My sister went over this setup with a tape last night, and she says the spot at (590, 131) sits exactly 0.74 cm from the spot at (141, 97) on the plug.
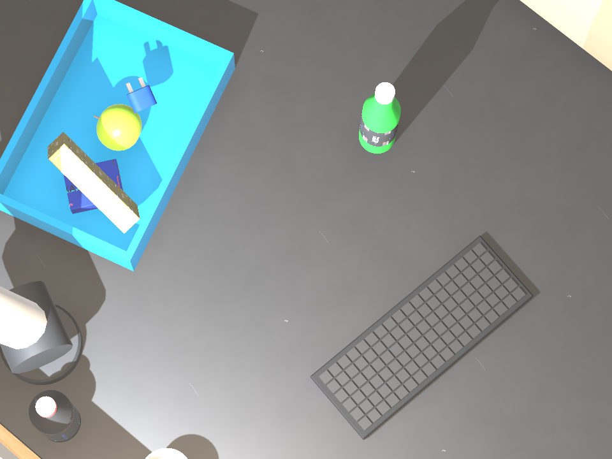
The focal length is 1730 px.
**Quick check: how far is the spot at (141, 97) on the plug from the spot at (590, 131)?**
It looks closer to 0.74 m, so I'd double-check that 0.74 cm.

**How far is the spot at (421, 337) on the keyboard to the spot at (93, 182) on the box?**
Approx. 0.57 m.

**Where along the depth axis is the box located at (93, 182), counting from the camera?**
Approx. 2.68 m.

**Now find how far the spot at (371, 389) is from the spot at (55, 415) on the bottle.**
Approx. 0.5 m.

